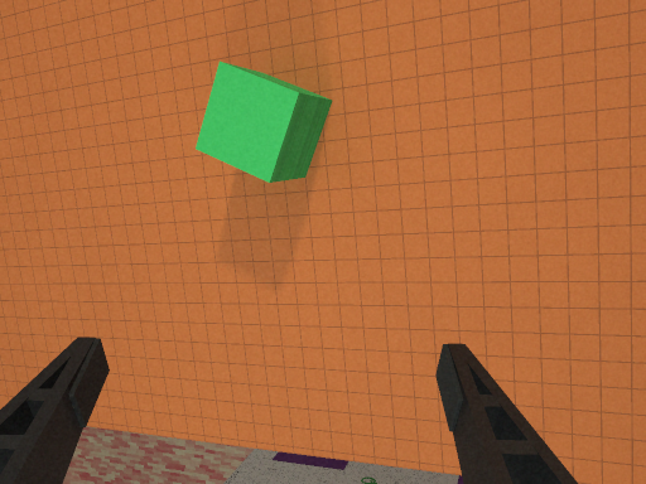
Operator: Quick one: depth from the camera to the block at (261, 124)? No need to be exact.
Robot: 22 centimeters
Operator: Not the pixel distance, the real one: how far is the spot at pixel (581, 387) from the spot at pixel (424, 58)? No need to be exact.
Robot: 16 centimeters
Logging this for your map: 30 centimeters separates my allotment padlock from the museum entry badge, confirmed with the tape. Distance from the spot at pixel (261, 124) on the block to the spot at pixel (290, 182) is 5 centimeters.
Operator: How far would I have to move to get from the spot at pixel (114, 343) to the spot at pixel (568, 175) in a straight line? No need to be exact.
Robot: 28 centimeters
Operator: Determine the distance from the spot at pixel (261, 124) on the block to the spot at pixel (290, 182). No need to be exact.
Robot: 5 centimeters
